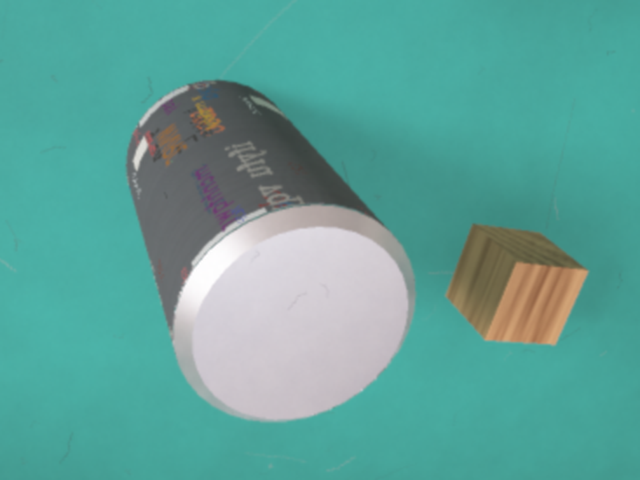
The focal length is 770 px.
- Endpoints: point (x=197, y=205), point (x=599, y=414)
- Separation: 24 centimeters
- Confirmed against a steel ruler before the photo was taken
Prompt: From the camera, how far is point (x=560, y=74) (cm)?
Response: 24.5 centimeters.

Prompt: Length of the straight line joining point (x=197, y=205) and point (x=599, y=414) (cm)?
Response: 24 centimeters.

